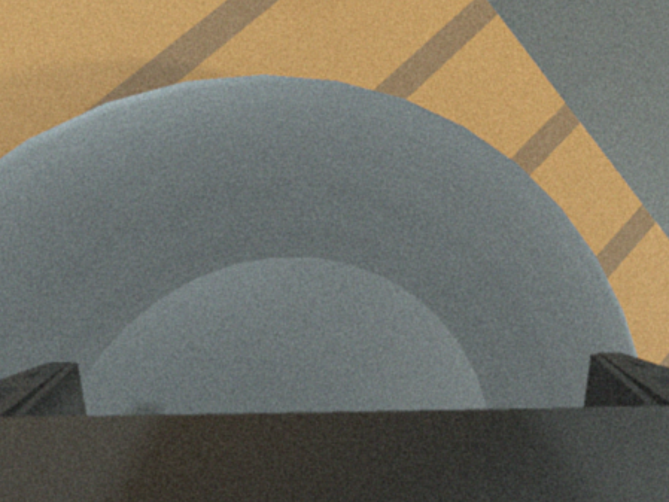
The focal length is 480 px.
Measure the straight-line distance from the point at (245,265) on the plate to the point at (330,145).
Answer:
0.05 metres
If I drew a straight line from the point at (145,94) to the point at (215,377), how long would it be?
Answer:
0.092 metres
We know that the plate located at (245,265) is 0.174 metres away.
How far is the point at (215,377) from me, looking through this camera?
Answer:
0.17 metres
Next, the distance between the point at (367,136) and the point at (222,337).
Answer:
0.088 metres
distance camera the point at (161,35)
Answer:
0.173 metres
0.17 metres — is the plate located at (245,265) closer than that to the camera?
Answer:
no
